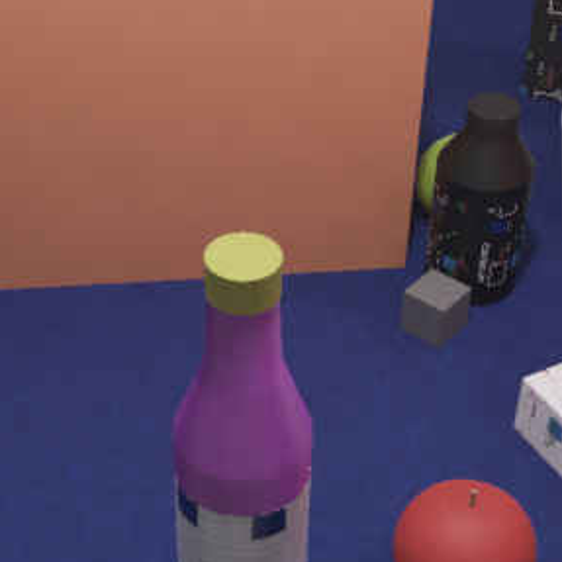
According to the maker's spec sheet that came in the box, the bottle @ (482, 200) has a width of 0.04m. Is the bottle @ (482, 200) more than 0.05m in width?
No.
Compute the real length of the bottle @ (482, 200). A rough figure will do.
0.08m.
